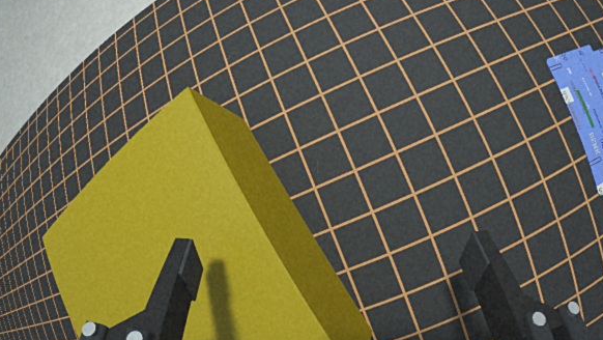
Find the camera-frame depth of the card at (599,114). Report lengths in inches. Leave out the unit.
5
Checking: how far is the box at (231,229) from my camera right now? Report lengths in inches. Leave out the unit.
4.6
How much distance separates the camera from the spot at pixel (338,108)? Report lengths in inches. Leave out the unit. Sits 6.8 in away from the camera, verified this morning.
6.8
